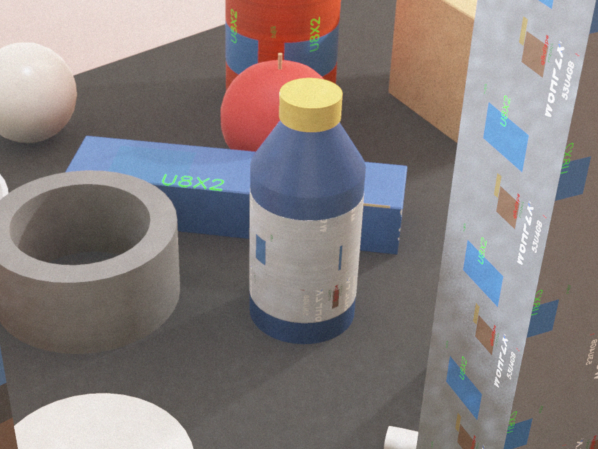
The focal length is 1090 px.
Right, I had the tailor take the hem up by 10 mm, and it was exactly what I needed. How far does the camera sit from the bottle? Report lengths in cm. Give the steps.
Actual span ≈ 14.1 cm
Opposite edges: (306, 343), (308, 78)
Span in pixels = √((308 - 306)² + (343 - 78)²) = 265 px
Depth = focal length × actual span / span in pixels = 1090 × 14.1 / 265 = 58.0 cm
